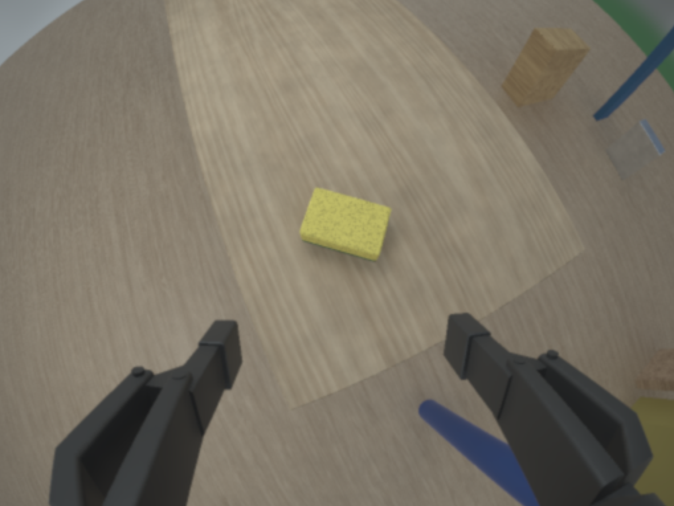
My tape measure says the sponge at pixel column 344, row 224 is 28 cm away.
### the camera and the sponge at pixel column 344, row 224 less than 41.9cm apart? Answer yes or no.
yes

